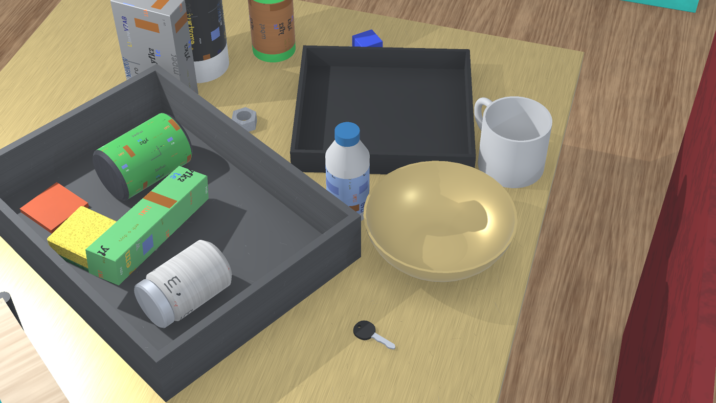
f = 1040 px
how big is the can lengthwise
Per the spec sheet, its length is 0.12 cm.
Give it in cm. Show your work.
0.12 cm can't be right, so I'll go by the picture.
Distance ≈ 133.7 cm
Edge pixels: (101, 181), (184, 131)
Size in pixels = √((184 - 101)² + (181 - 131)²) = 97 px
Physical size = distance × size in pixels / focal length = 133.7 × 97 / 1040 = 12.5 cm
